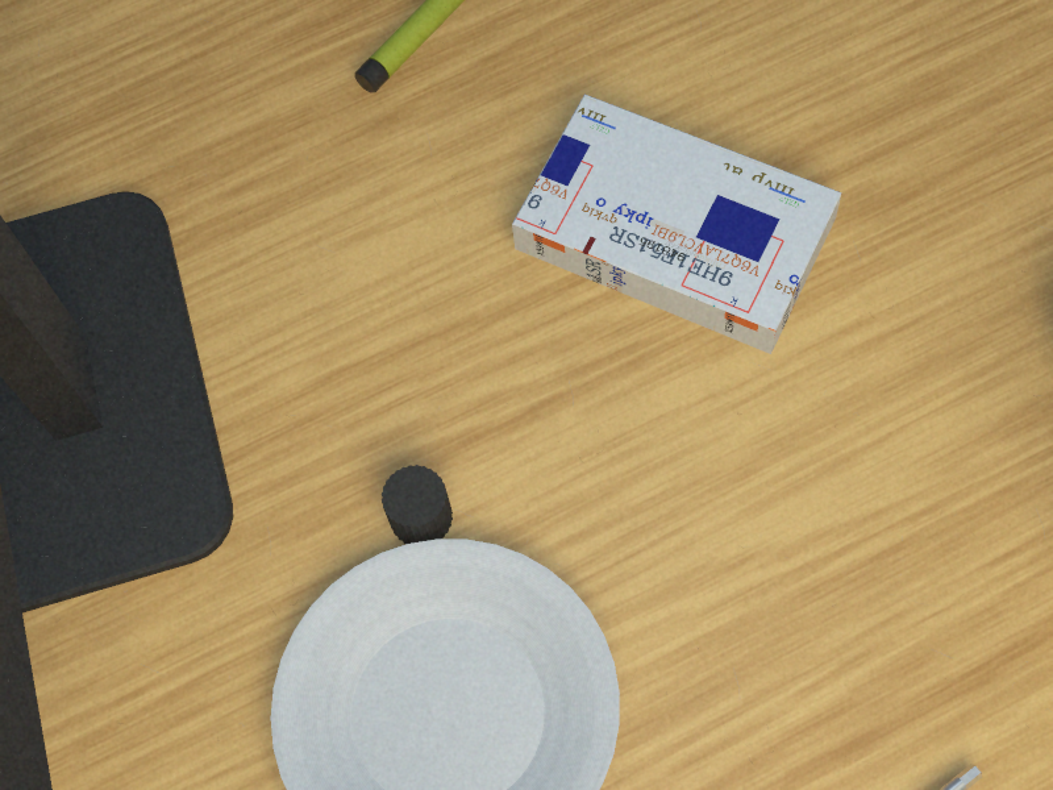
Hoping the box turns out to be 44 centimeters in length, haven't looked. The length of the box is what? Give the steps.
Distance from the camera ≈ 85.2 cm
Endpoints: (544, 165), (808, 274)
Apparent size = √((808 - 544)² + (274 - 165)²) = 286 px
Focal length ≈ 1640 px
Physical size = distance from the camera · apparent size / focal length = 85.2 · 286 / 1640 = 14.9 cm
